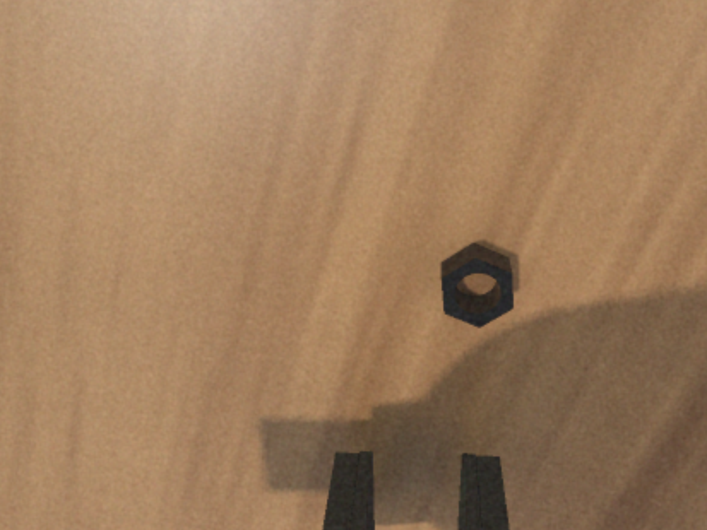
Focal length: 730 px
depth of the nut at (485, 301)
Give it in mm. Approximately 102 millimetres.
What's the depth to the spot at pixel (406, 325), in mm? The camera is 107 millimetres from the spot at pixel (406, 325).
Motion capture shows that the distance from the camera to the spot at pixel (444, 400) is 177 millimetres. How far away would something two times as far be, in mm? That comes to 354 millimetres.
